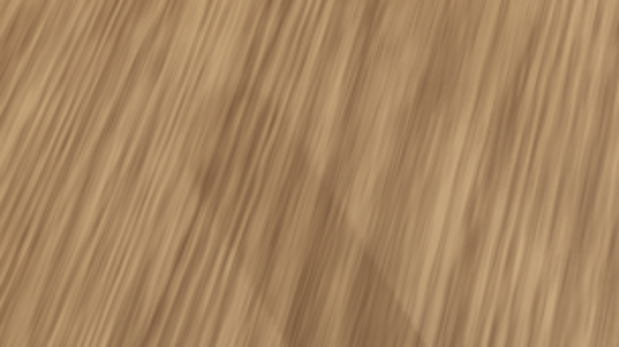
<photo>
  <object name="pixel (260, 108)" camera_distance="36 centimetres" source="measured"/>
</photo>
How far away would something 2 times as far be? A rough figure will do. Going by the figure you gave, it's 72 centimetres.
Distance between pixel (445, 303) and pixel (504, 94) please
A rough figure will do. It comes to 10 centimetres.
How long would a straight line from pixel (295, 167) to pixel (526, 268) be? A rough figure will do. I get 12 centimetres.
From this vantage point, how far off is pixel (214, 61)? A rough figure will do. 37 centimetres from the camera.
